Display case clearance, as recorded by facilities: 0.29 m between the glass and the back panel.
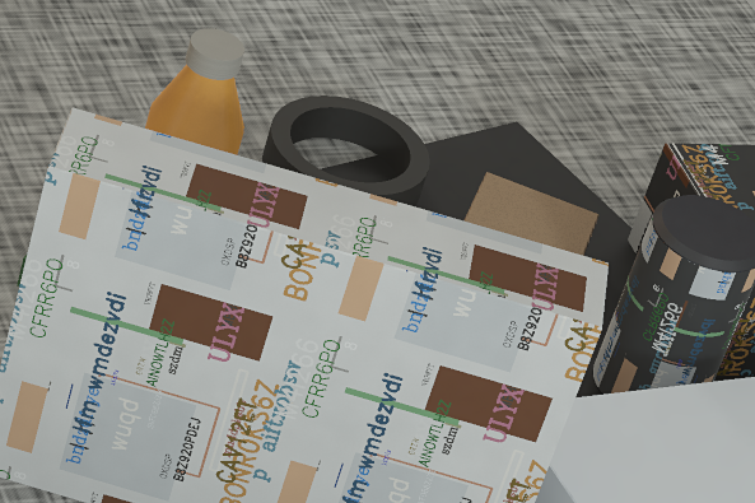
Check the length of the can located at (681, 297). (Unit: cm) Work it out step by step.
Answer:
Distance ≈ 164.3 cm
Opposite edges: (649, 389), (722, 202)
Apparent size = sqrt((722 - 649)^2 + (389 - 202)^2) = 201 px
Focal length ≈ 2930 px
Physical size = distance * apparent size / focal length = 164.3 * 201 / 2930 = 11.3 cm
